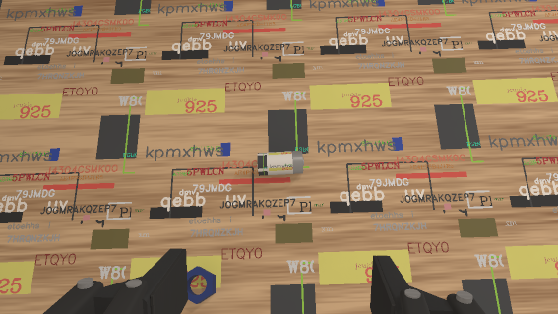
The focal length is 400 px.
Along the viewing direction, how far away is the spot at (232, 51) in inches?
20.1 in.
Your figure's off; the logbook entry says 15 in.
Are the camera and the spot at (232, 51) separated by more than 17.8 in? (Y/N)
N.
